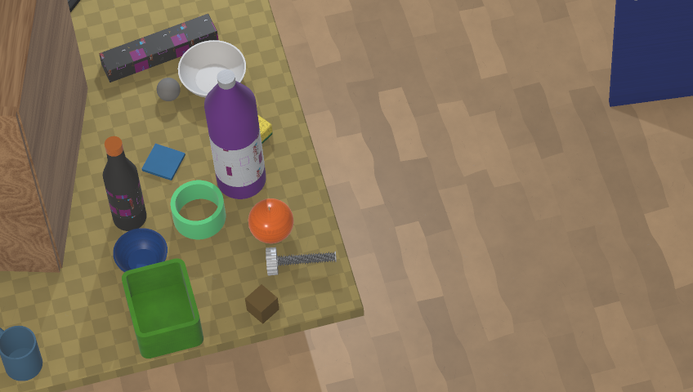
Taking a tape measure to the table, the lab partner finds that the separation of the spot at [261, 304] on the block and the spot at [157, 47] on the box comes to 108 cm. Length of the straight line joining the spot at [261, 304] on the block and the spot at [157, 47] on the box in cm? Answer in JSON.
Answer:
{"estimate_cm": 108}
